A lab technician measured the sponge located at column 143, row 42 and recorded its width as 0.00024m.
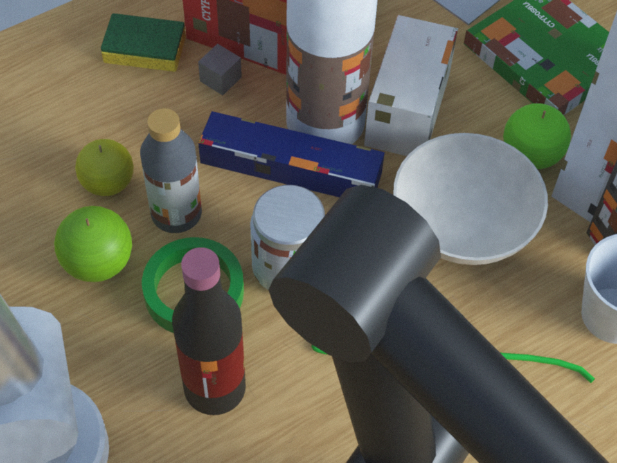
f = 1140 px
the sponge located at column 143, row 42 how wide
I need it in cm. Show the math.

0.00024m can't be right, so I'll go by the picture.
Depth ≈ 131.3 cm
Endpoints: (140, 67), (146, 17)
Size in pixels = √((146 − 140)² + (67 − 17)²) = 50 px
Real size = depth × size in pixels / focal length = 131.3 × 50 / 1140 = 5.8 cm
